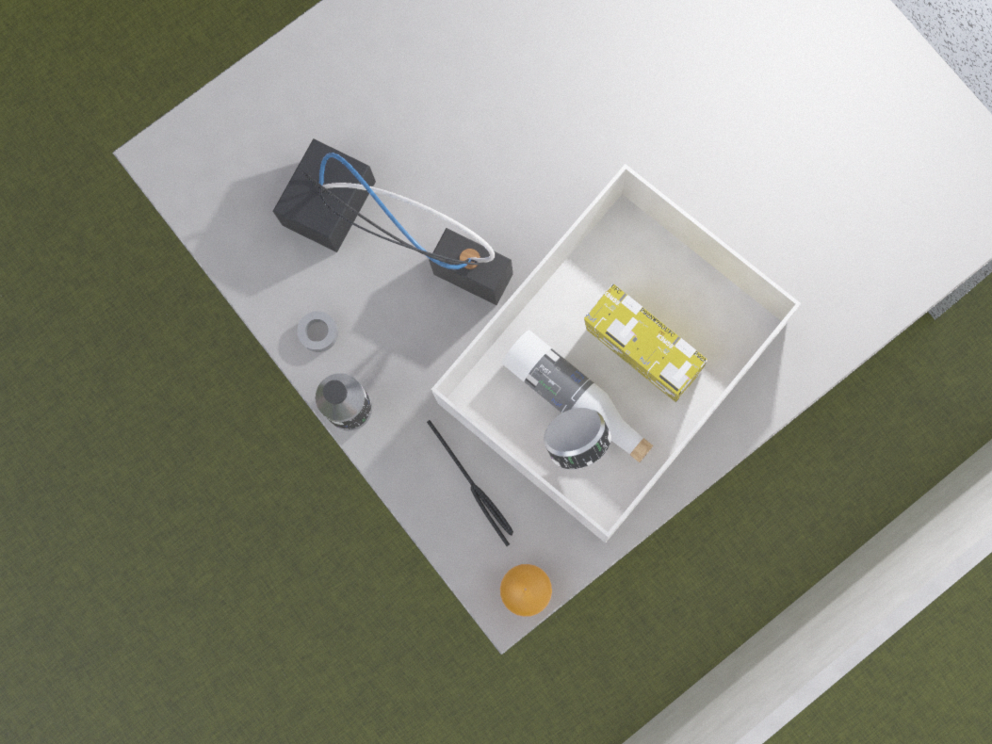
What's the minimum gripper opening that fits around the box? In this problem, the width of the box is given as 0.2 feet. 0.2 feet wide.
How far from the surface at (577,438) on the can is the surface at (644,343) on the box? I get 0.4 feet.
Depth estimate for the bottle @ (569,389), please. Depth: 5.8 feet.
